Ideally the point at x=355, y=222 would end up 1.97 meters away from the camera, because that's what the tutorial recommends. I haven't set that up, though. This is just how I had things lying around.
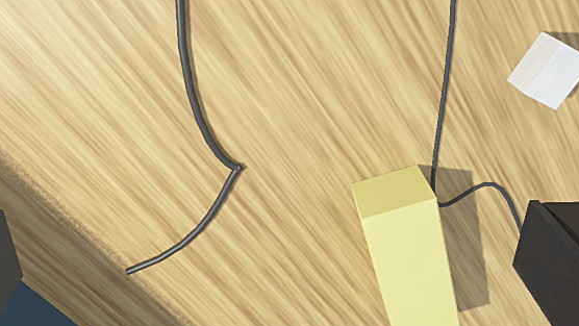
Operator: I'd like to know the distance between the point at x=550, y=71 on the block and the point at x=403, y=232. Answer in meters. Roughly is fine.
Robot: 0.15 meters or so.
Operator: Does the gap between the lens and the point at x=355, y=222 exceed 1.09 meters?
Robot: Nope
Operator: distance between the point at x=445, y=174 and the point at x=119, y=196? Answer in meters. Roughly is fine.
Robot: Around 0.27 meters, point to point.
